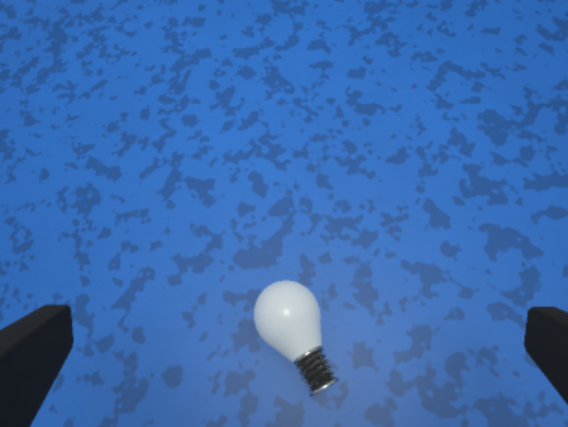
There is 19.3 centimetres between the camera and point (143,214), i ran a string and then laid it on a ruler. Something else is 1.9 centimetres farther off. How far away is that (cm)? 21.2
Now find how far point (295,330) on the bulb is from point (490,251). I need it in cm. 8.8
